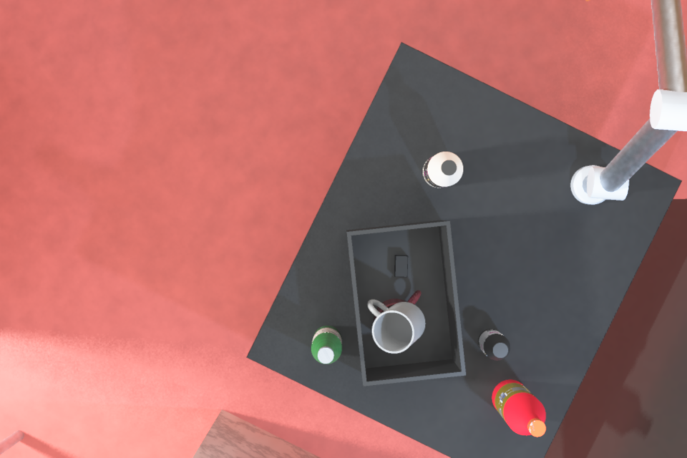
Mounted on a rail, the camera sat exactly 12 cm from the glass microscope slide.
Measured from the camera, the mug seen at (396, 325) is 204 cm away.
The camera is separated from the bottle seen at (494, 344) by 201 cm.
